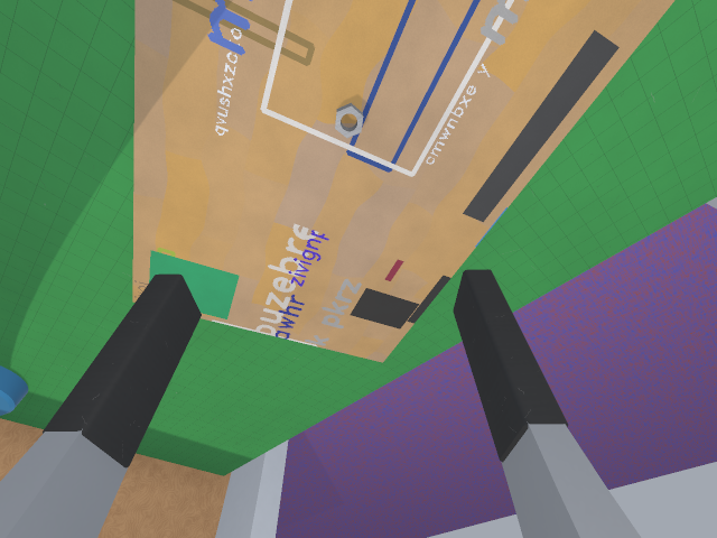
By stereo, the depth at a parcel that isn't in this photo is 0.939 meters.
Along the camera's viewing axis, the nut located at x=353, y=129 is 0.198 meters out.
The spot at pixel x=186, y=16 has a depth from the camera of 0.167 meters.
